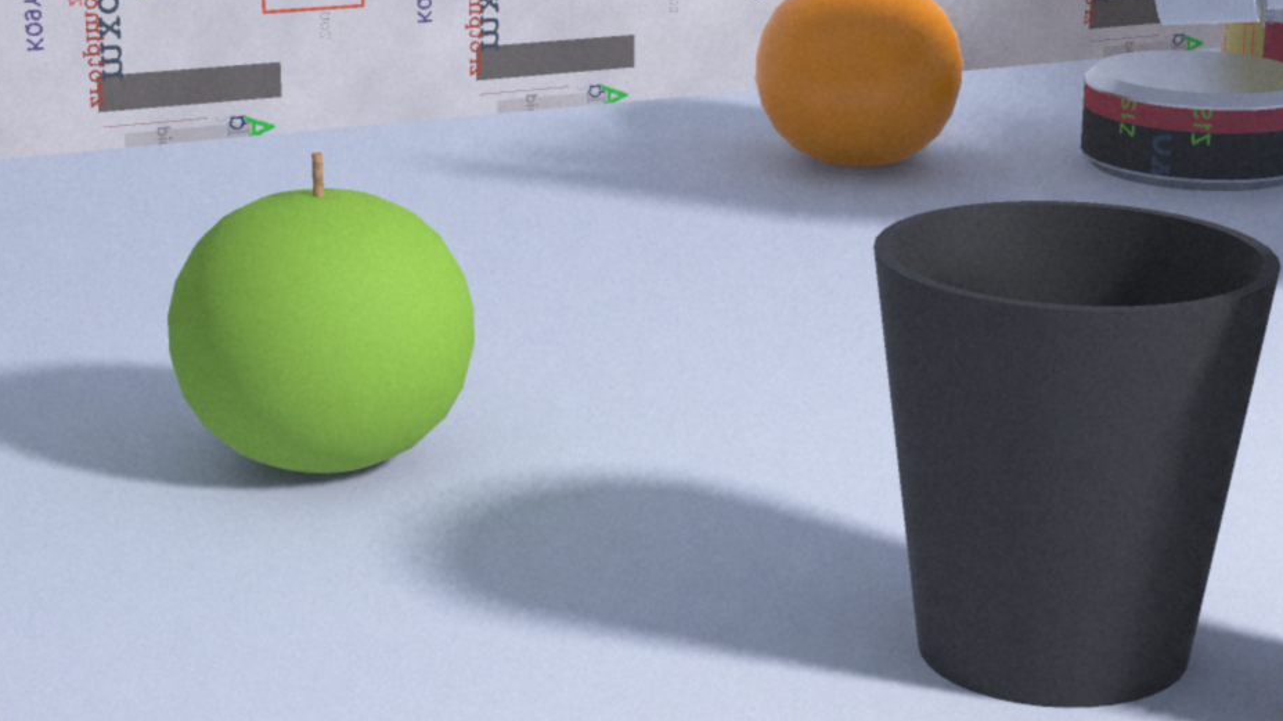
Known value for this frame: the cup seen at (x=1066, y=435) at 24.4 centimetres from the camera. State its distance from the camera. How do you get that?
Depth = 24.4 cm (given)
Answer: 24.4 cm
